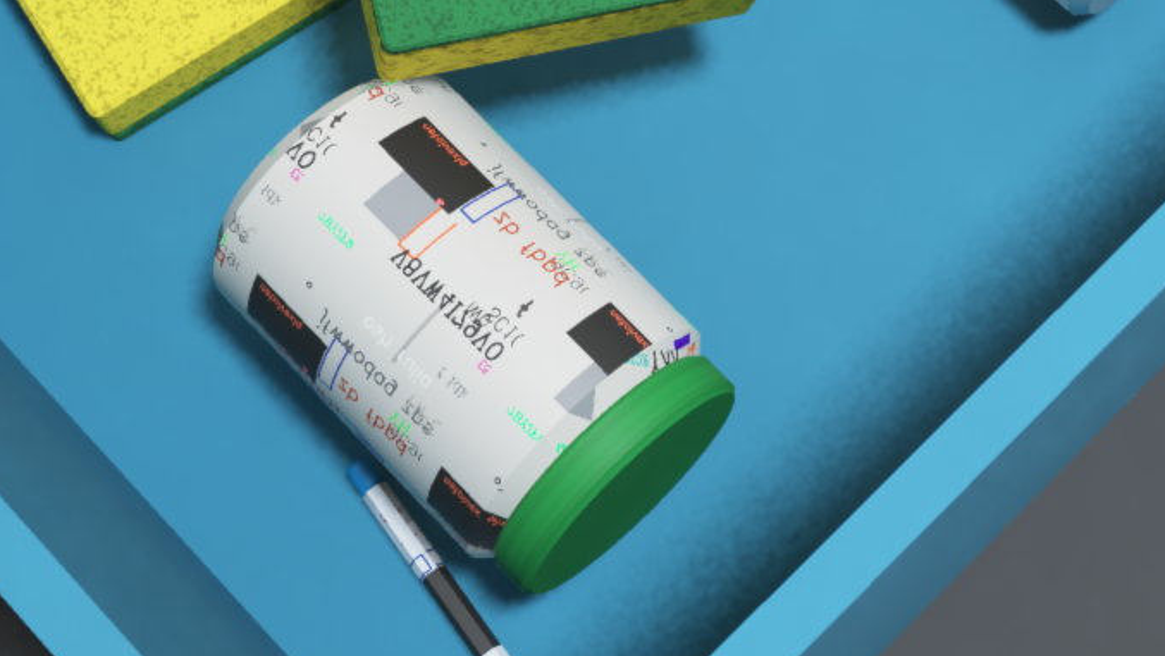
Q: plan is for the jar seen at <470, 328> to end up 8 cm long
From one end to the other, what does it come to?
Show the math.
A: Distance ≈ 61.4 cm
Edges: (282, 141), (652, 511)
Apparent size = √((652 - 282)² + (511 - 141)²) = 523 px
Focal length ≈ 2170 px
Real size = distance × apparent size / focal length = 61.4 × 523 / 2170 = 14.8 cm
